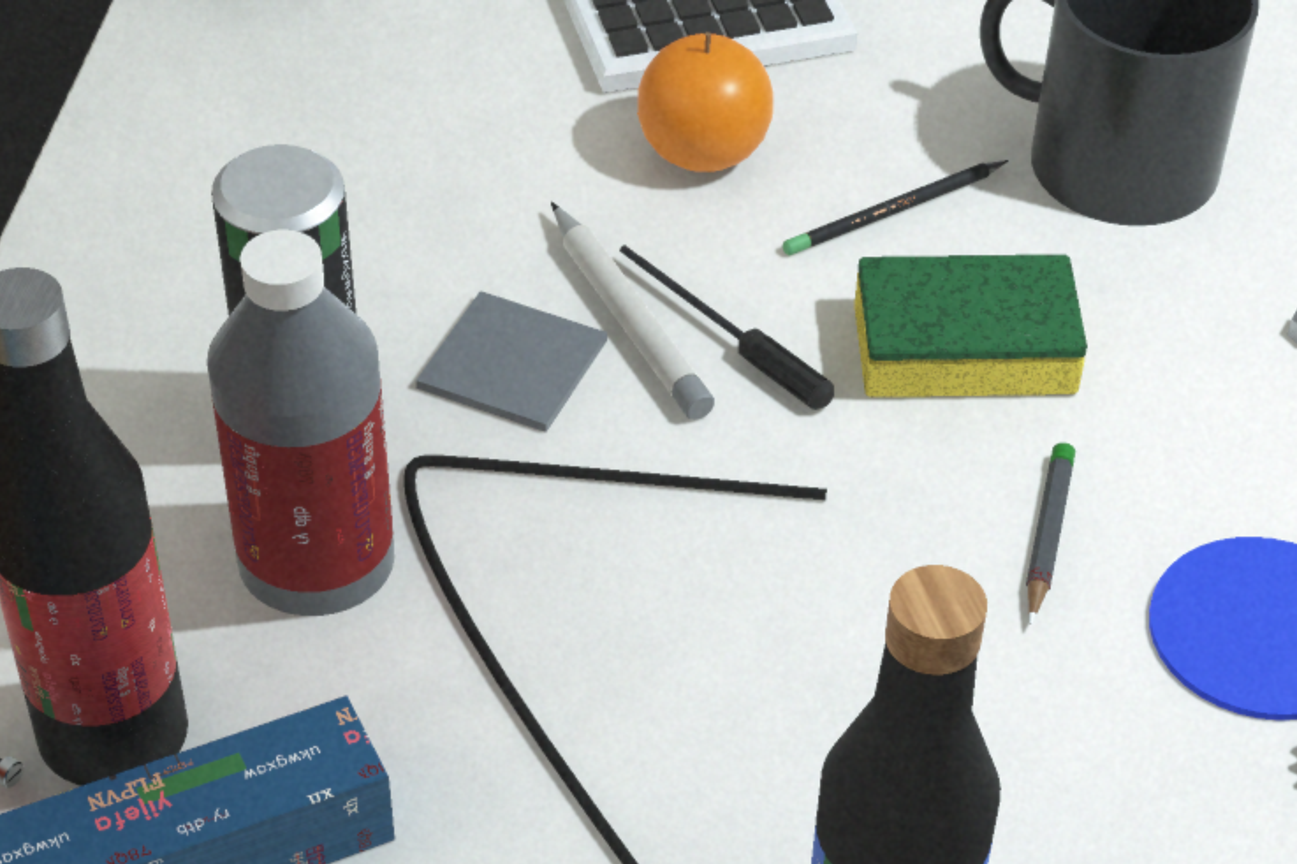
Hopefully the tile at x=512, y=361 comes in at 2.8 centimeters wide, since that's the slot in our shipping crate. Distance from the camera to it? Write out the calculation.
Physical span ≈ 6.4 cm
Endpoints: (446, 338), (578, 382)
Apparent span = sqrt((578 - 446)^2 + (382 - 338)^2) = 139 px
Focal length ≈ 2750 px
Distance from the camera = focal length * physical span / apparent span = 2750 * 6.4 / 139 = 126.6 cm
